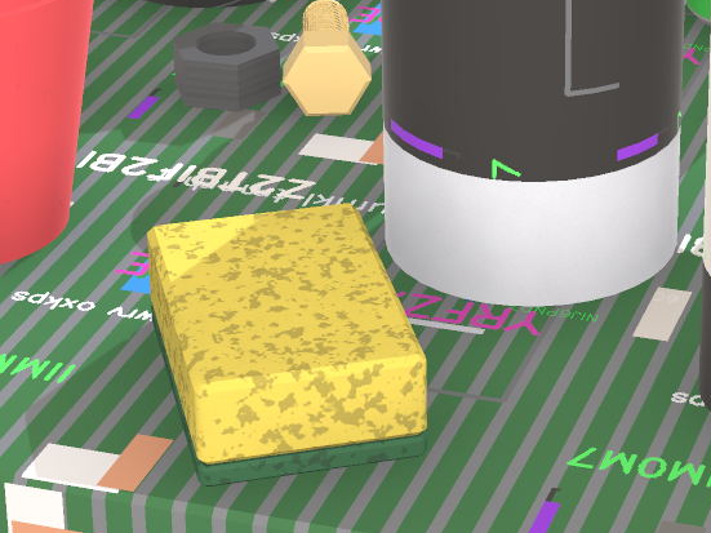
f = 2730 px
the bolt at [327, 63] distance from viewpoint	0.888 meters
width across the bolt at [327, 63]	0.027 meters
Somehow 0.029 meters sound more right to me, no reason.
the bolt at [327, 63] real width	0.027 meters
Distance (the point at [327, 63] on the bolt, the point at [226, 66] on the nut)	0.034 meters
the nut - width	0.034 meters
